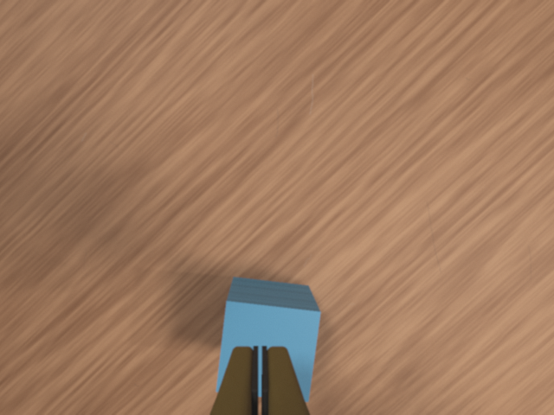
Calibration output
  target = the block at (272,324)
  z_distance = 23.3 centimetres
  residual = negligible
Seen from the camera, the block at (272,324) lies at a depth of 23.3 centimetres.
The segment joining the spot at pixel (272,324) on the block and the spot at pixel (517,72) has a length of 25.6 centimetres.
